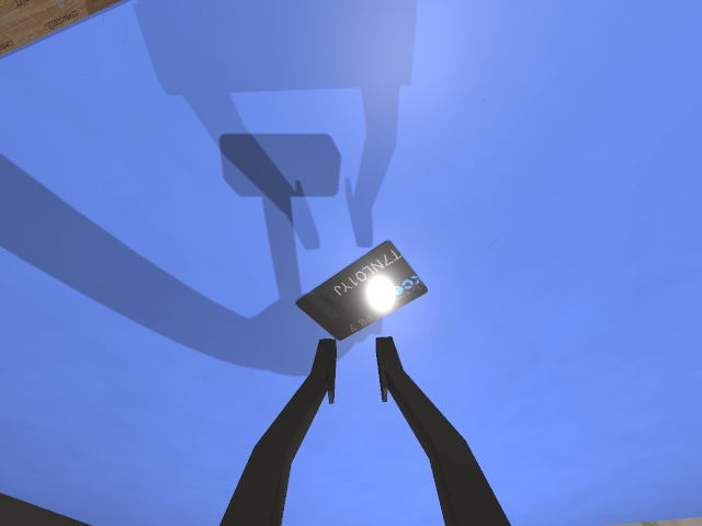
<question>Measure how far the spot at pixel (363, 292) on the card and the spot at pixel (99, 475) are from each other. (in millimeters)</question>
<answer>About 480 millimetres apart.</answer>
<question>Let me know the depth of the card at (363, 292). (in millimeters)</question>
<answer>About 181 millimetres.</answer>
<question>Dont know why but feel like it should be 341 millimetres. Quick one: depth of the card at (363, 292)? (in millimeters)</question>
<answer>Roughly 181 millimetres.</answer>
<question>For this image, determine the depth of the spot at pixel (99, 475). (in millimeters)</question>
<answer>Approximately 343 millimetres.</answer>
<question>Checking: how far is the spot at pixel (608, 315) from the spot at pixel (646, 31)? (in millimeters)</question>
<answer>Around 185 millimetres.</answer>
